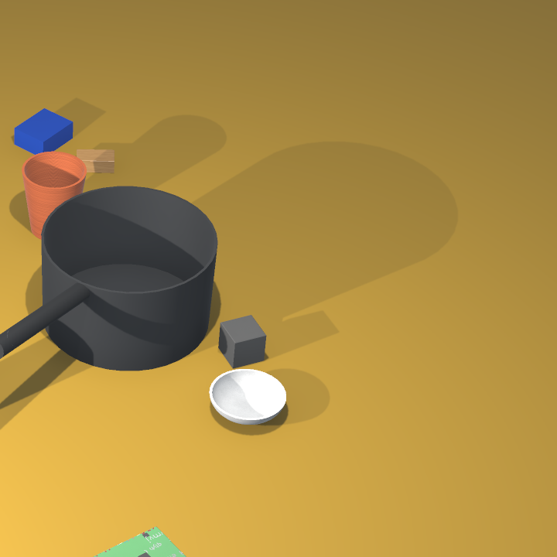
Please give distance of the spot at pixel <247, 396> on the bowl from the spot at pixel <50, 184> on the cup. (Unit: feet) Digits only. 1.3
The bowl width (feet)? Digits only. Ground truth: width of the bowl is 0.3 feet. 0.3
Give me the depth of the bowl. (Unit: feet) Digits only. 8.4
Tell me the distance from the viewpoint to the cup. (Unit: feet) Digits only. 9.3
